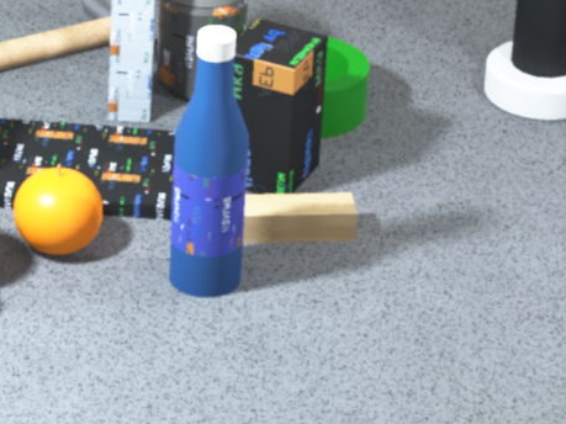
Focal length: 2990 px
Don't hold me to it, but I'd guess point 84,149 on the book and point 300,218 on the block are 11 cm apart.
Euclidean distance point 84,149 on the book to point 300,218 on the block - 22 cm
